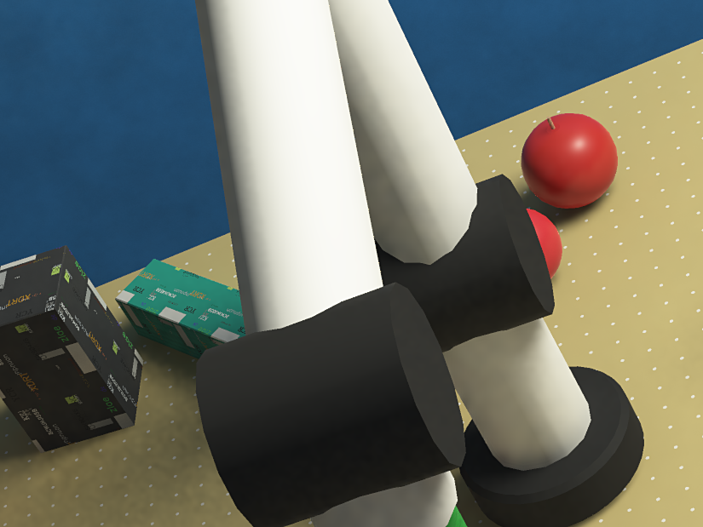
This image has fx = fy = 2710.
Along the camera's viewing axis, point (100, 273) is 8 feet out.
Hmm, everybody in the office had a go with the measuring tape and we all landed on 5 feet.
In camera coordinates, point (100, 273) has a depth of 5 feet.
